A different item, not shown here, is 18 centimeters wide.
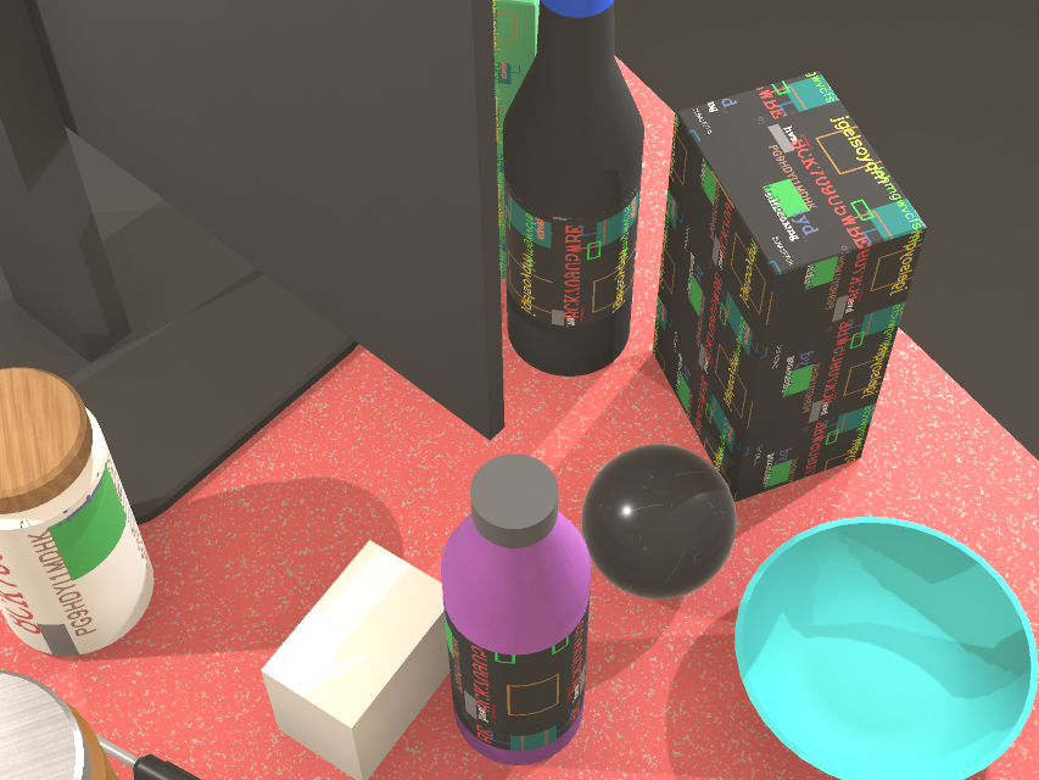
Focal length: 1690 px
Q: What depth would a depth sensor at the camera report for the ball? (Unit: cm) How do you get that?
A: Physical size ≈ 6.5 cm
Endpoints: (603, 467), (713, 576)
Size in the image = √((713 - 603)² + (576 - 467)²) = 155 px
Distance from the camera = focal length · physical size / size in the image = 1690 · 6.5 / 155 = 70.9 cm
